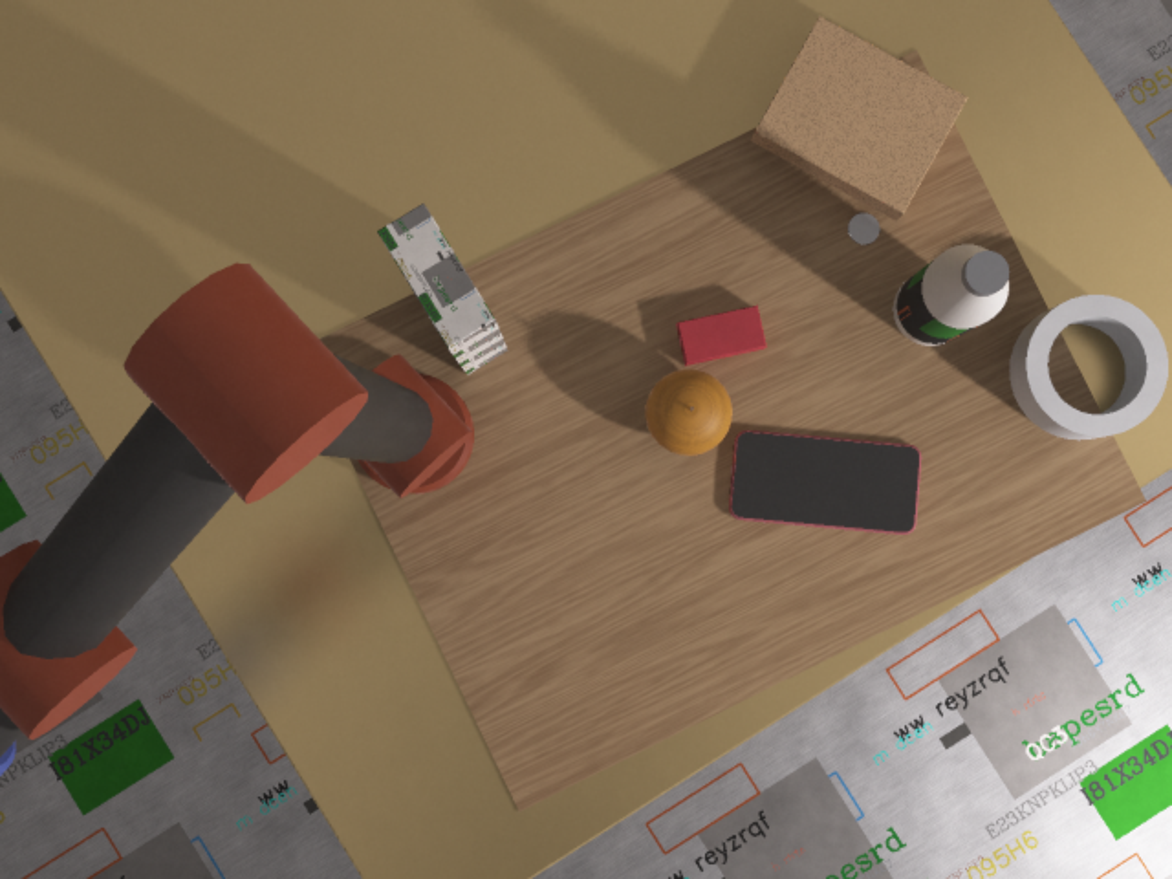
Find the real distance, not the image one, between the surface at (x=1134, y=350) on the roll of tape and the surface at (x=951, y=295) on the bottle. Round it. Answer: Approx. 8 in
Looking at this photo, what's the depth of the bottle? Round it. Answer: Approx. 44 in
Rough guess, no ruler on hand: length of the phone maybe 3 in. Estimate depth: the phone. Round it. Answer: Approx. 49 in
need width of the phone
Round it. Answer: Approx. 3 in
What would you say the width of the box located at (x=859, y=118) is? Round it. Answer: Approx. 5 in
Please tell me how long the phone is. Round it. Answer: Approx. 6 in
